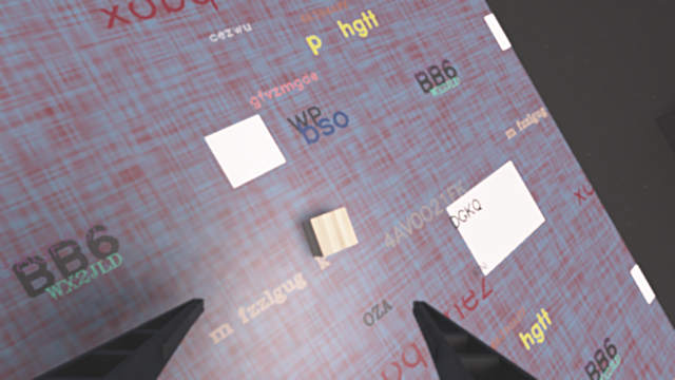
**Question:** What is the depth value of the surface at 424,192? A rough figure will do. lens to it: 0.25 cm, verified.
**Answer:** I think there's been a mix-up: it looks like 0.25 m, not 0.25 cm.

